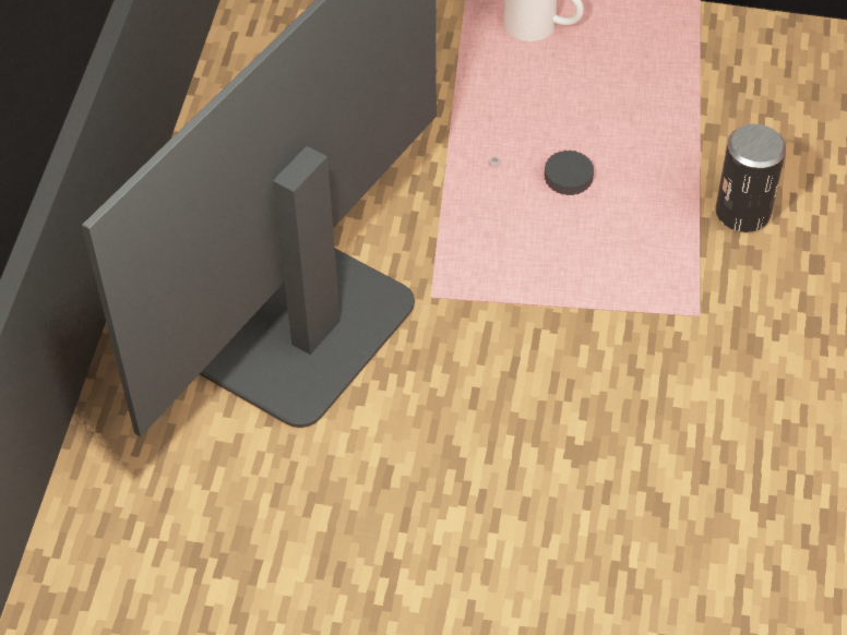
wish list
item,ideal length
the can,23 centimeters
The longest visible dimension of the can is 13 centimeters.
